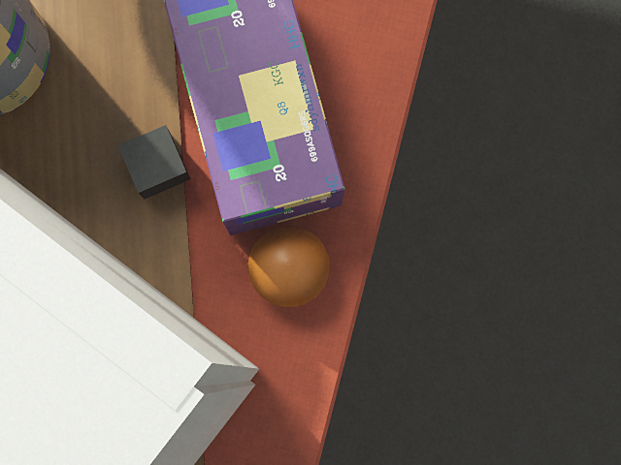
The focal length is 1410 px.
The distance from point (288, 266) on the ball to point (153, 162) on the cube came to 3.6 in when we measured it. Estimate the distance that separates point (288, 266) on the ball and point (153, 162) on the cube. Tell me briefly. The stated value is 3.6 in.
